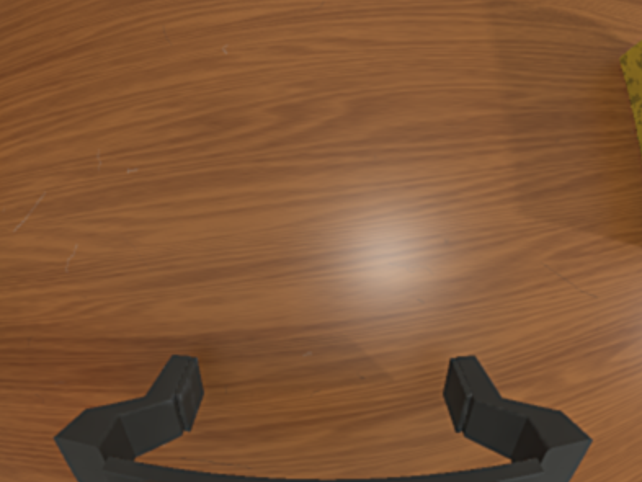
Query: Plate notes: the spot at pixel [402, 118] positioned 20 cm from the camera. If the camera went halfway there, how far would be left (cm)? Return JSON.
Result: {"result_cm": 10}
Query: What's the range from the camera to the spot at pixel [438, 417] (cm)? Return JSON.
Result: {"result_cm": 18.5}
